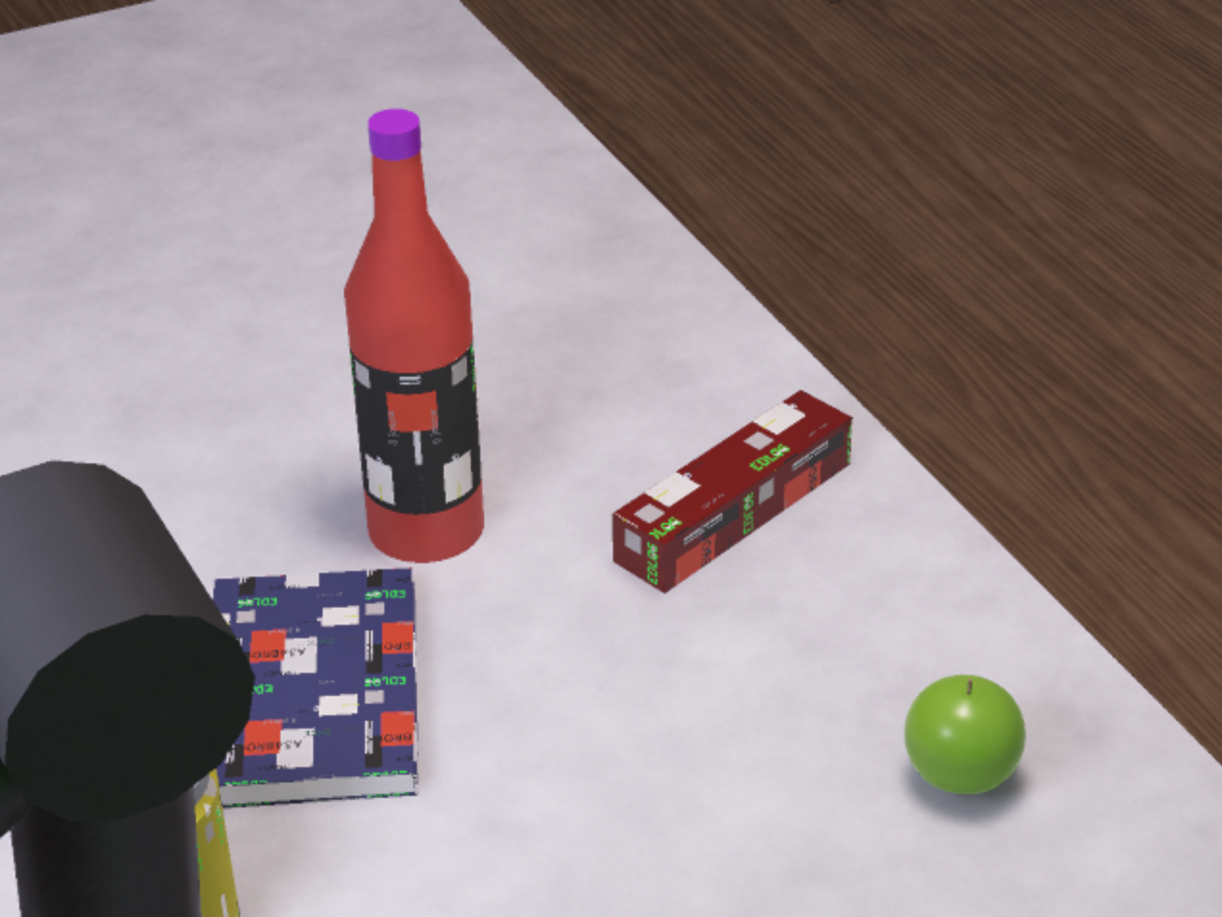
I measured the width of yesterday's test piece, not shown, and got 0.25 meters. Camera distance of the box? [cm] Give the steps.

Real span ≈ 5.9 cm
Endpoints: (706, 452), (758, 526)
Span in the image = √((758 - 706)² + (526 - 452)²) = 90 px
Focal length ≈ 2380 px
Distance = focal length × real span / span in the image = 2380 × 5.9 / 90 = 156.0 cm
